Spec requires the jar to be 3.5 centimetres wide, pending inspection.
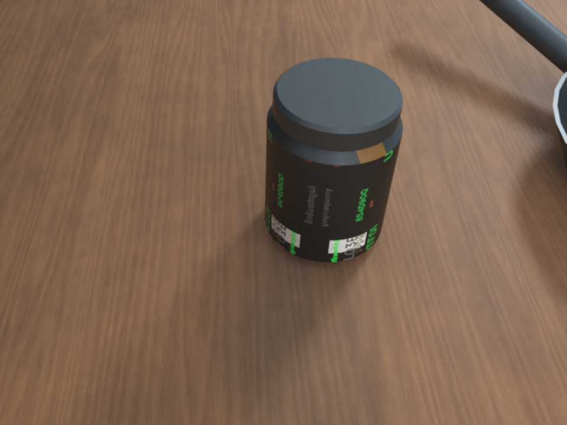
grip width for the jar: 7.2 centimetres
